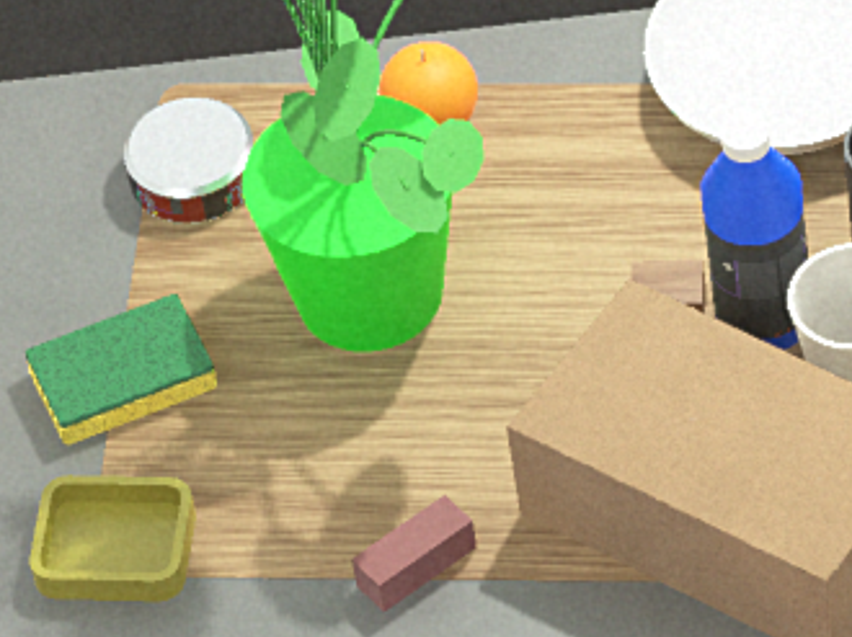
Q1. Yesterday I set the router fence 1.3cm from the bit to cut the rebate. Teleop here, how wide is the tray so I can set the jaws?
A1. 10cm.

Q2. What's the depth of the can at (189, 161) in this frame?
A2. 417cm.

